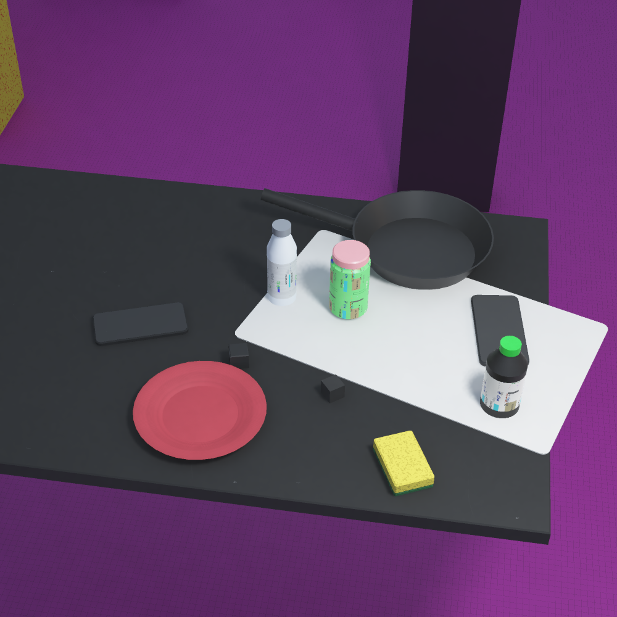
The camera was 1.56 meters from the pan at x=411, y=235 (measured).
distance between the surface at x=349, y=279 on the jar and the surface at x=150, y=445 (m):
0.32
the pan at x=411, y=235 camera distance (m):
1.56
